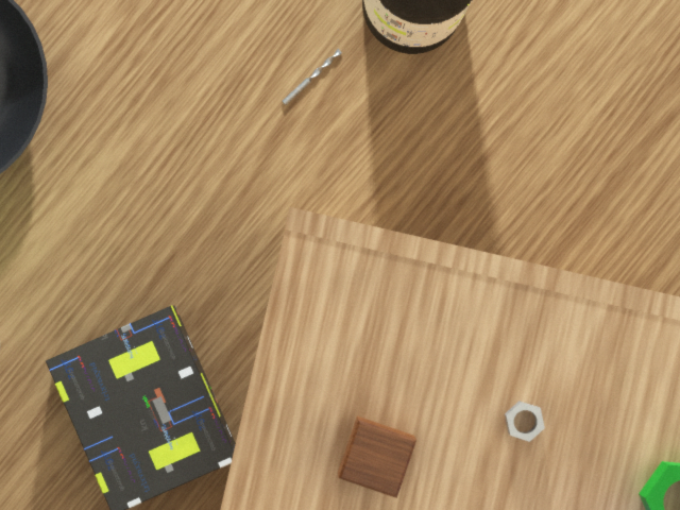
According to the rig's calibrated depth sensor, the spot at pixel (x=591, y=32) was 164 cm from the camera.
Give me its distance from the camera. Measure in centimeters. 164
